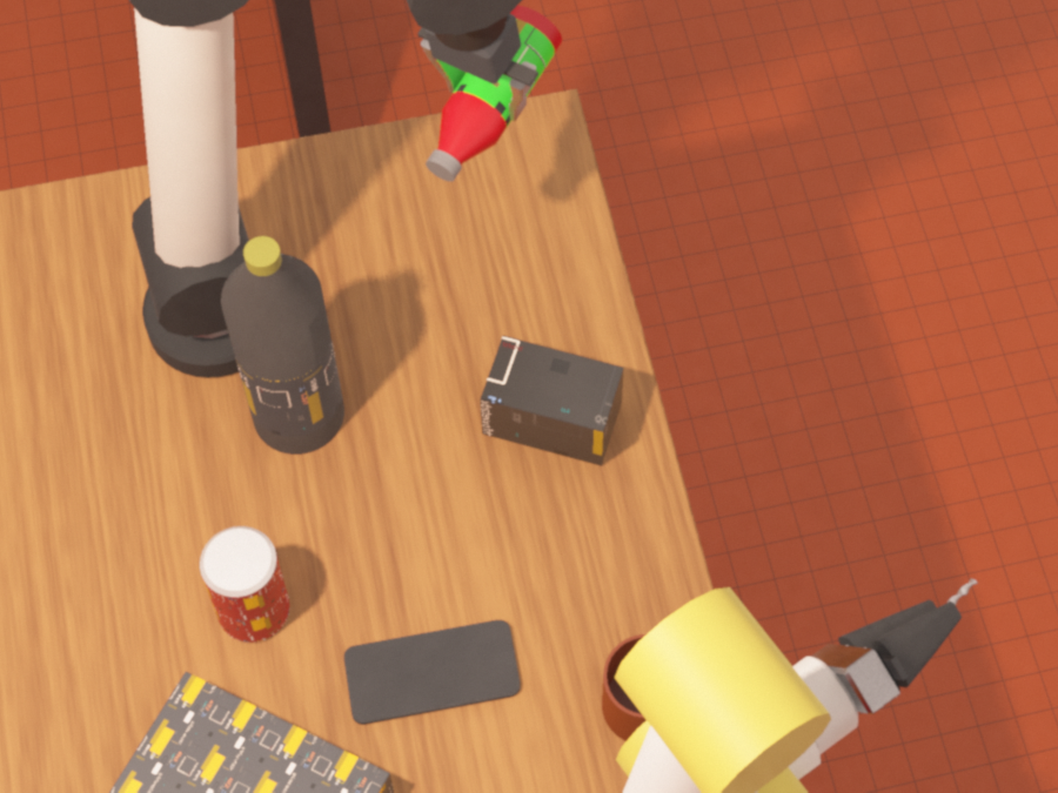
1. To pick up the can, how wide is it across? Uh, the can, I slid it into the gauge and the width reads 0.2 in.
I think there's been a mix-up: it looks like 0.2 ft, not 0.2 in.
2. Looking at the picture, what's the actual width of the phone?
0.2 ft.
